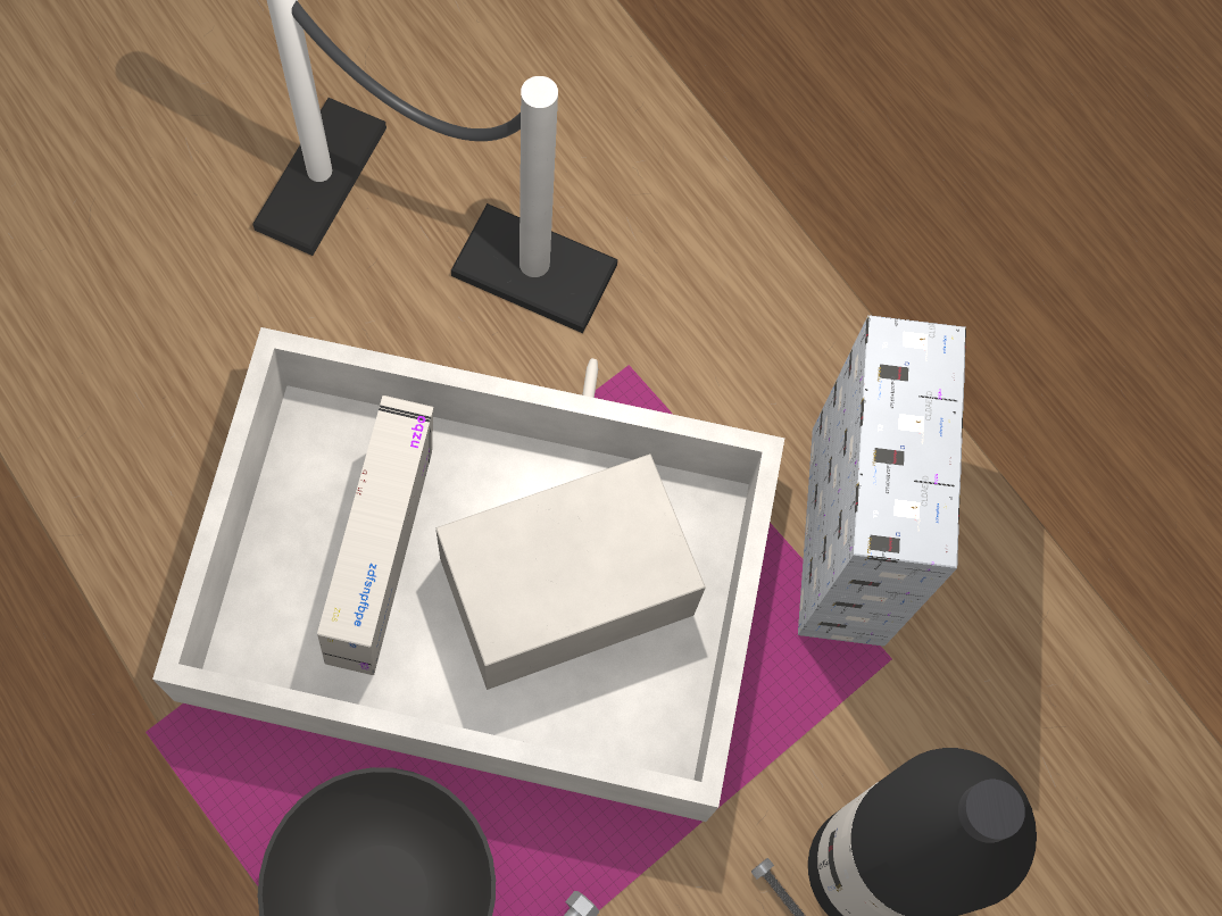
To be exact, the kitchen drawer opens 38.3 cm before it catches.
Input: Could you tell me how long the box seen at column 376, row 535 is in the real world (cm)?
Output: 18.8
